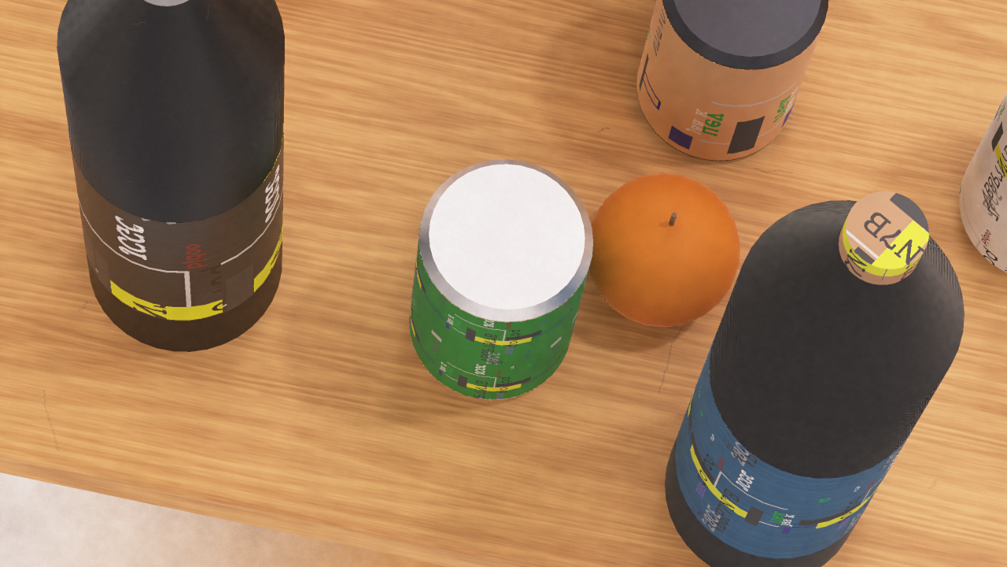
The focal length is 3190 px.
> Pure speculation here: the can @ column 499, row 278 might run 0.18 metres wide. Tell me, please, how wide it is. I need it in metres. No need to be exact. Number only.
0.07
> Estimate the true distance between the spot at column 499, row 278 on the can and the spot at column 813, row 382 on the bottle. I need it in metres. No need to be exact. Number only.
0.19
